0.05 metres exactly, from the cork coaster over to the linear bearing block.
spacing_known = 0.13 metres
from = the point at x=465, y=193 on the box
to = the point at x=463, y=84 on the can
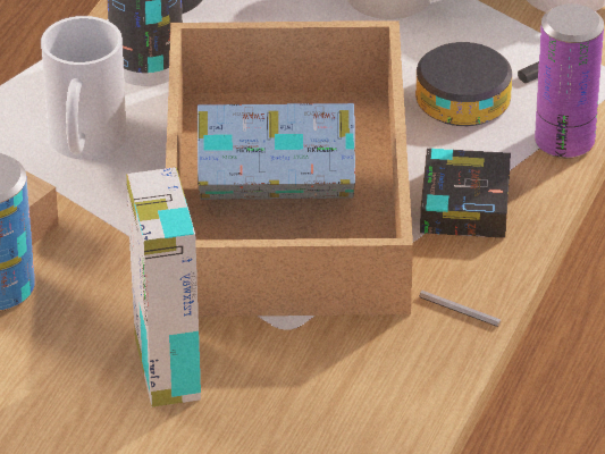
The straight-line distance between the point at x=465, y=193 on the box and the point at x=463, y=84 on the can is 0.13 metres.
